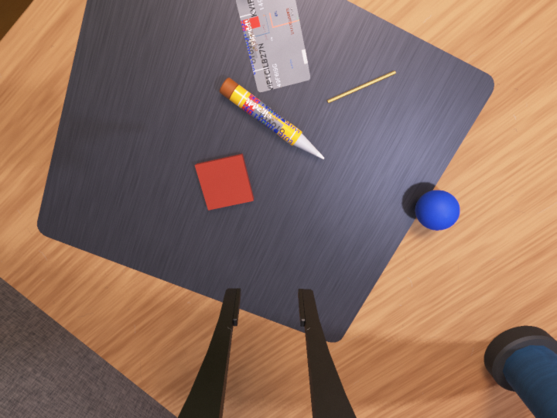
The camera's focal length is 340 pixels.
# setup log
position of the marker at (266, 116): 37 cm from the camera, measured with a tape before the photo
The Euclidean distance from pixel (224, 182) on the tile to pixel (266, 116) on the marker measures 9.3 cm.
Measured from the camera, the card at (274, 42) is 36.3 cm away.
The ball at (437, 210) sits 37.7 cm from the camera.
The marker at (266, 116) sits 37 cm from the camera.
